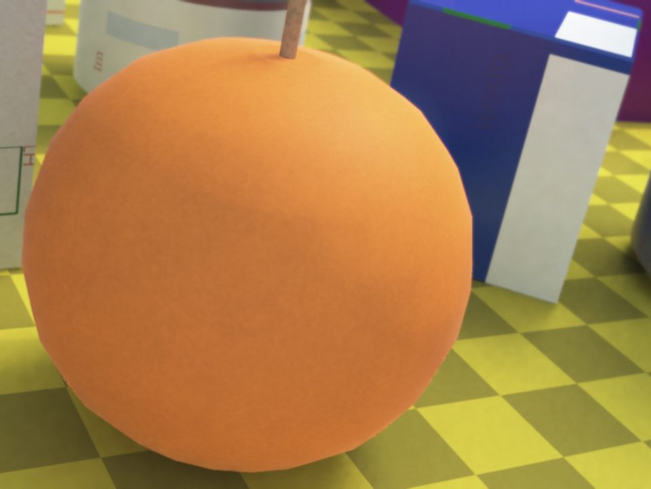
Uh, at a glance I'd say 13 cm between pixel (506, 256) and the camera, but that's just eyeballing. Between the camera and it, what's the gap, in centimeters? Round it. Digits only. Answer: 25
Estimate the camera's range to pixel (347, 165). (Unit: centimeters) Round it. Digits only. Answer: 14
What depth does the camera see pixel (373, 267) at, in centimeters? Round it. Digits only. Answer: 14
